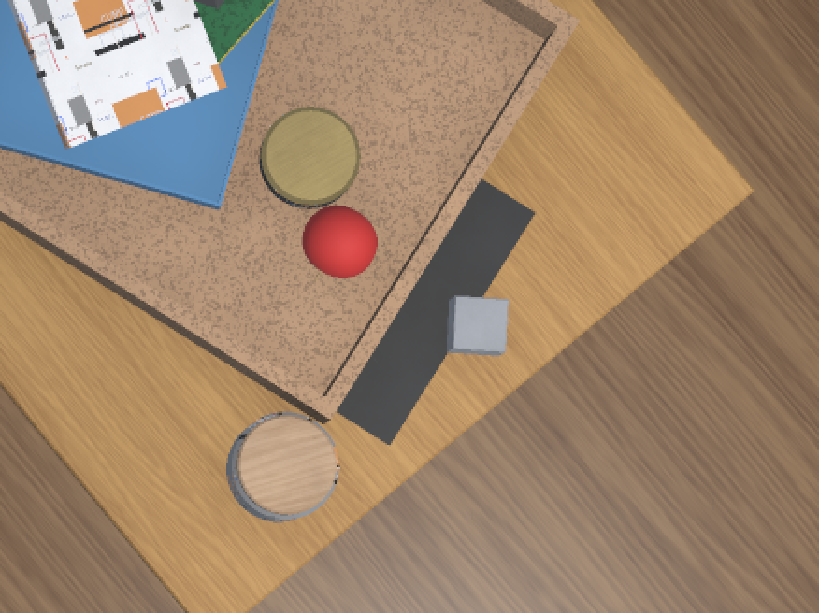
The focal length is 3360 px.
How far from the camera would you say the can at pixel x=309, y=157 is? Approximately 2.86 meters
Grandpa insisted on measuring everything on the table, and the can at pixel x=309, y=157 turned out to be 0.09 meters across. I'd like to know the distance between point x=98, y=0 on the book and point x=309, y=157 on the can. Approximately 0.23 meters
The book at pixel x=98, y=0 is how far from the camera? Approximately 2.94 meters
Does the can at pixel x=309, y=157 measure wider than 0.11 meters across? No
